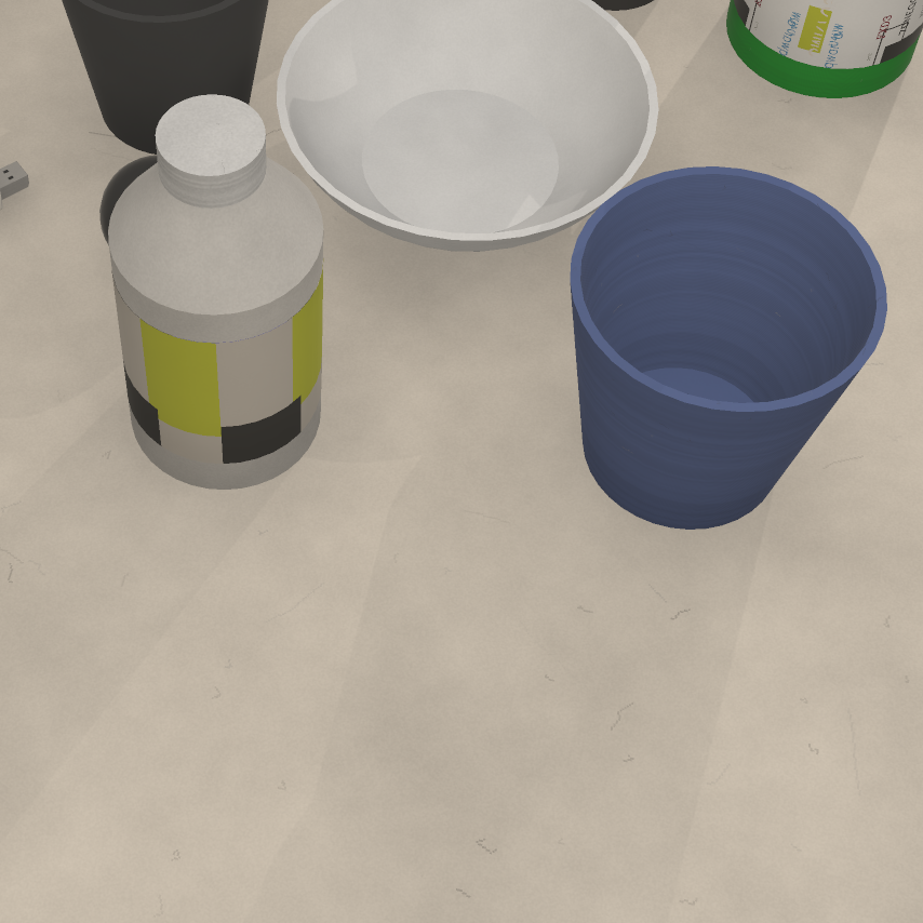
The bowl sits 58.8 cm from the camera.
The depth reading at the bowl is 58.8 cm.
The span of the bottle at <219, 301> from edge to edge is 5 cm.
